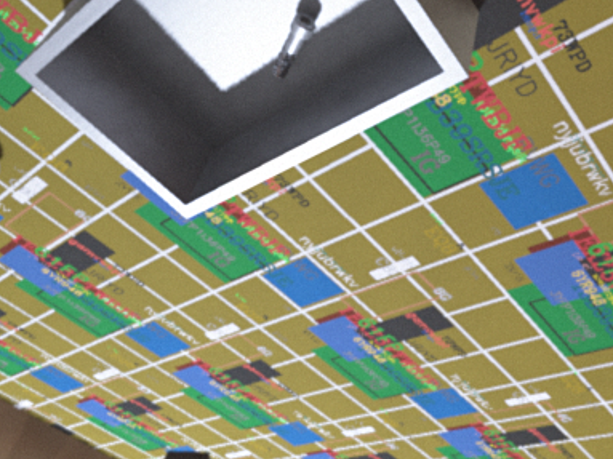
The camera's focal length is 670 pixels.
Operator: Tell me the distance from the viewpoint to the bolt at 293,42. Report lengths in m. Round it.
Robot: around 0.36 meters
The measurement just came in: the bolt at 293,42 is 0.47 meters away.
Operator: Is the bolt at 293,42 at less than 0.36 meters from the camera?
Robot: no
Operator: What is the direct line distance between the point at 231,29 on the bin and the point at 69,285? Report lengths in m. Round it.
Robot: around 0.45 meters
